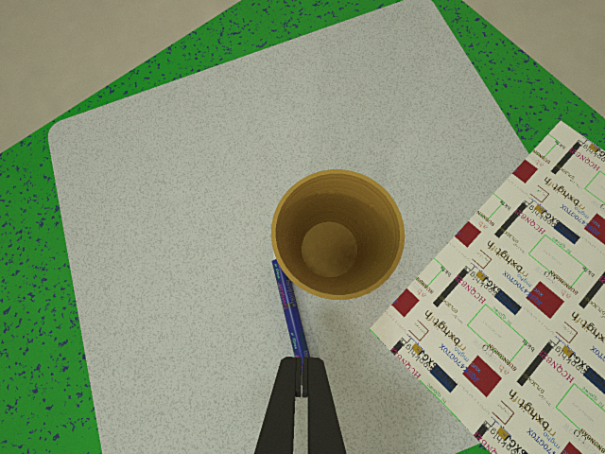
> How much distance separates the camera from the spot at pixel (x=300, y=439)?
22.5 cm.
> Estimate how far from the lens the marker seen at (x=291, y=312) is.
About 23.5 cm.
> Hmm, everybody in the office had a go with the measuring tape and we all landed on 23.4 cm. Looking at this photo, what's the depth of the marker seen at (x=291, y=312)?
It's 23.4 cm.
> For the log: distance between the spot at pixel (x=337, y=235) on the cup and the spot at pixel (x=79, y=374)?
It comes to 27.3 cm.
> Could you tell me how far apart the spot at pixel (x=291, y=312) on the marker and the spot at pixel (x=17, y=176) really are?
Straight line: 33.7 cm.
